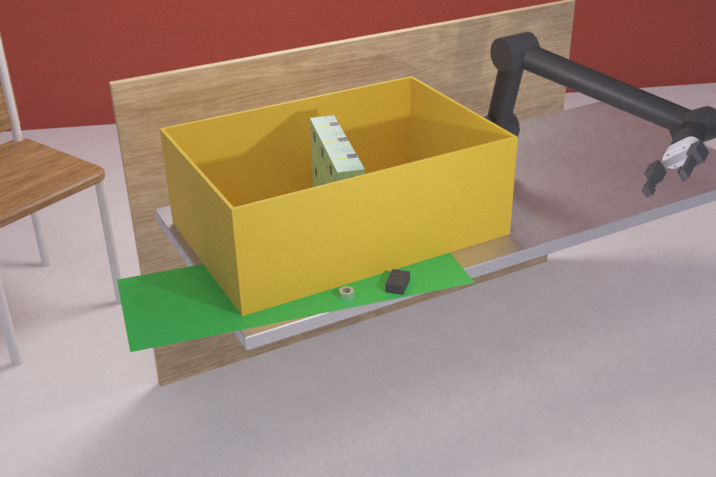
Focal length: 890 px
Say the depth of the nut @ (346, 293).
The z-distance from the camera to the nut @ (346, 293) is 1.66 meters.
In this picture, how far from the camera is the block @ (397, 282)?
The block @ (397, 282) is at a depth of 1.68 meters.
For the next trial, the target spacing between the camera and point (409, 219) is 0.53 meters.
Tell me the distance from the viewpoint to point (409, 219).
The distance from the camera to point (409, 219) is 1.71 meters.
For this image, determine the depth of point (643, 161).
The distance from the camera to point (643, 161) is 2.16 meters.
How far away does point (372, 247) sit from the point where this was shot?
Point (372, 247) sits 1.7 meters from the camera.
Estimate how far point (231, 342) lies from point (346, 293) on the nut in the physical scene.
The 3D distance between point (346, 293) on the nut and point (231, 342) comes to 0.93 meters.
